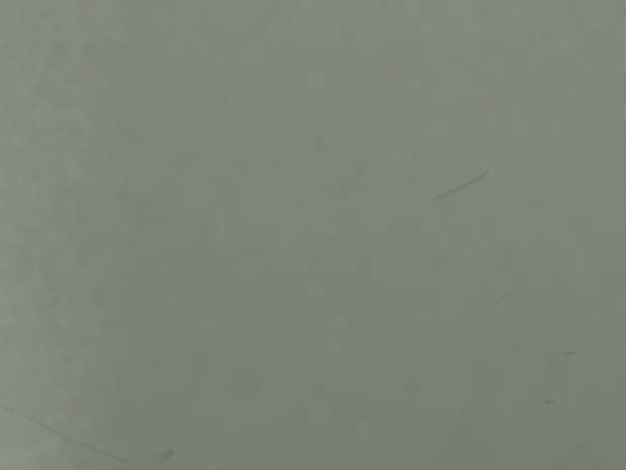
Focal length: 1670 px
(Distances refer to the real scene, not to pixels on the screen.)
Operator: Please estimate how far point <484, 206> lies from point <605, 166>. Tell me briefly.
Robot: Just about 0.016 m.
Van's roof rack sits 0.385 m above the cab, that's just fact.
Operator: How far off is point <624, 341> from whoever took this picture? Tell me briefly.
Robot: 0.247 m from the camera.
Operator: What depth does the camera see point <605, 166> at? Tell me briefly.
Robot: 0.219 m or so.
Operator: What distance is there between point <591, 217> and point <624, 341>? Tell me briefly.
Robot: Estimated: 0.029 m.
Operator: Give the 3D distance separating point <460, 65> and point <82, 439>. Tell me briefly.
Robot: roughly 0.08 m
